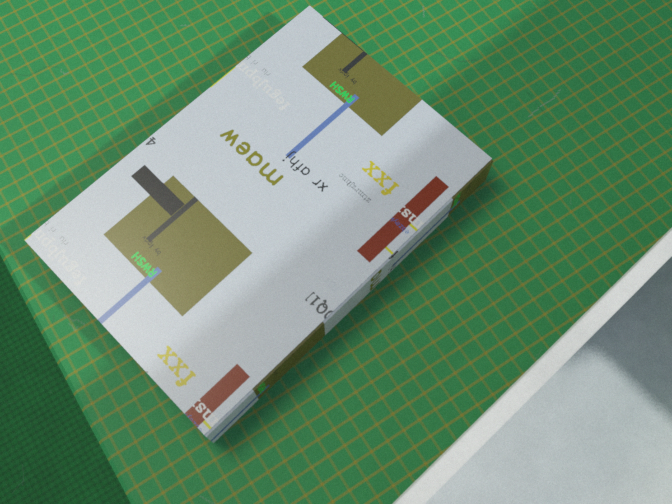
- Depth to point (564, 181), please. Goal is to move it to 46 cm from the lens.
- 38.8 cm
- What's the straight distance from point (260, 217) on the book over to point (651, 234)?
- 18.5 cm
